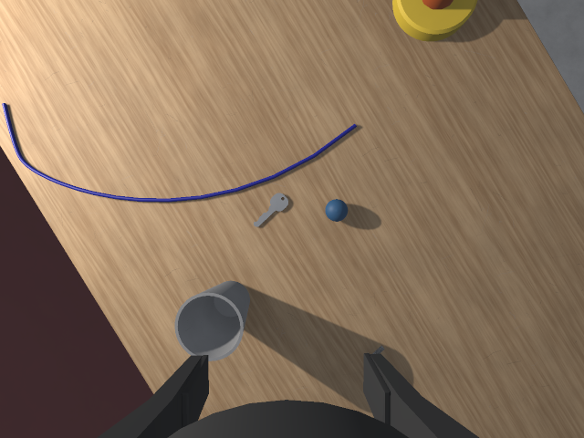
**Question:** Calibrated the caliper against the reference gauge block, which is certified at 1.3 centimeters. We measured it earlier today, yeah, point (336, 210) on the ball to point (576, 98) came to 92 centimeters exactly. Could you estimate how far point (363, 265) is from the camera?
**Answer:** 33.5 centimeters.

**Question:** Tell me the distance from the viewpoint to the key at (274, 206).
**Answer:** The camera is 33.3 centimeters from the key at (274, 206).

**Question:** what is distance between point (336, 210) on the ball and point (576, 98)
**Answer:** 92 centimeters

